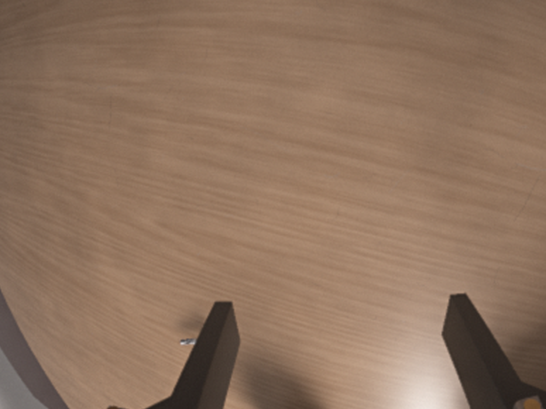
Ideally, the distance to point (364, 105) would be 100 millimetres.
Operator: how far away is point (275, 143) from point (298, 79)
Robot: 27 millimetres
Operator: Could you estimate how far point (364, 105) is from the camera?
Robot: 118 millimetres
